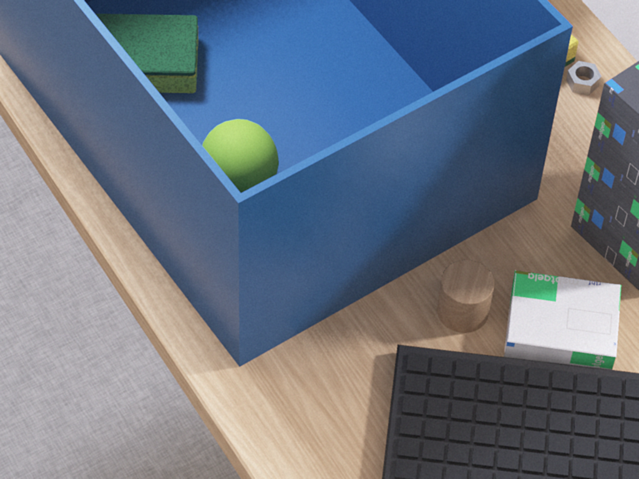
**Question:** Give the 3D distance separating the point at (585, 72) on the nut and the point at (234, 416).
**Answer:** 46 cm

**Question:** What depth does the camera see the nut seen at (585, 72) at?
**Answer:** 172 cm

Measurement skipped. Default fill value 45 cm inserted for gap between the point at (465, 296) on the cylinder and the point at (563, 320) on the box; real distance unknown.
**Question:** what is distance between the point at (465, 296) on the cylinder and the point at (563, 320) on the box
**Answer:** 8 cm

